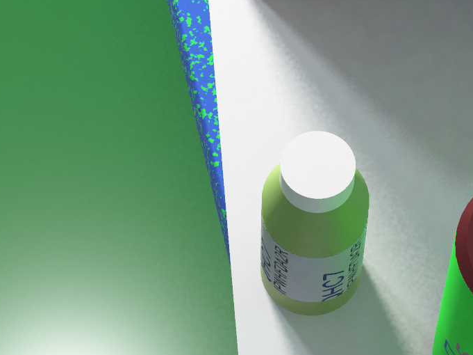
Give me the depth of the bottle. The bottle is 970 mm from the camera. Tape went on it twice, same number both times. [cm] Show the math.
Depth = 97.0 cm (from the question)
Answer: 97.0 cm
